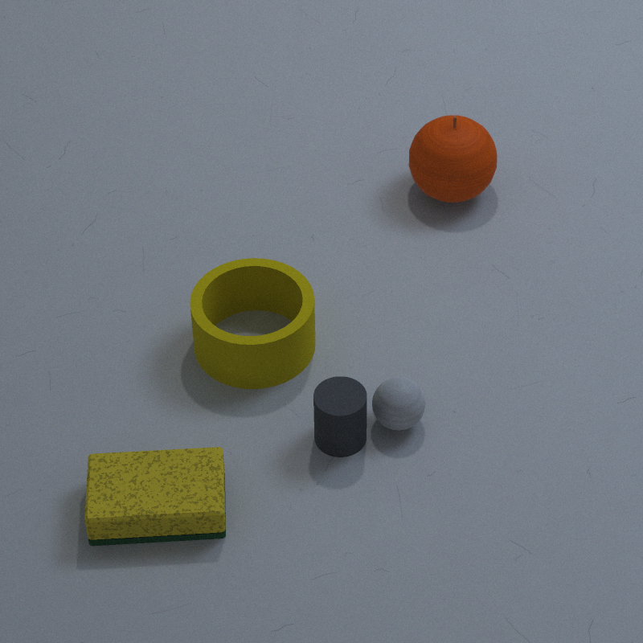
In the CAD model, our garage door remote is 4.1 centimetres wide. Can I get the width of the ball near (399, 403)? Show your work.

Distance from the camera ≈ 122.4 cm
Endpoints: (372, 403), (424, 403)
Size in pixels = 424 − 372 = 52 px
Focal length ≈ 1680 px
Actual size = distance from the camera × size in pixels / focal length = 122.4 × 52 / 1680 = 3.8 cm
